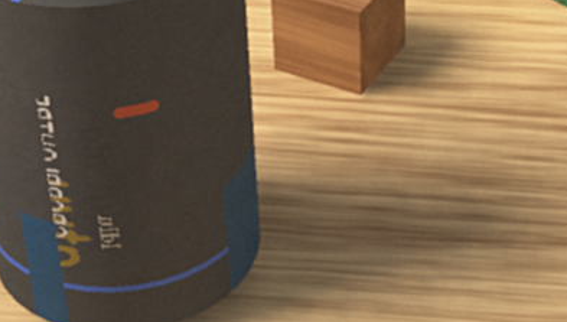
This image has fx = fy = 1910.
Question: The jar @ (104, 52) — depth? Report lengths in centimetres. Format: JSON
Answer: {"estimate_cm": 41.7}

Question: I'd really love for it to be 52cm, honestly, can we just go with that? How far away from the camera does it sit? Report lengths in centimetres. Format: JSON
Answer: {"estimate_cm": 41.7}

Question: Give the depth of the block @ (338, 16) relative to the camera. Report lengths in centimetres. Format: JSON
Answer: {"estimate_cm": 53.7}

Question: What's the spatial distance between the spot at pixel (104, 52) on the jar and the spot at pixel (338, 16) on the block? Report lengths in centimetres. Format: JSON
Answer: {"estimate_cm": 13.3}

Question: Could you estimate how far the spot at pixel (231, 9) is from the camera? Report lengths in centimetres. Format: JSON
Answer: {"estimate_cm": 43.5}

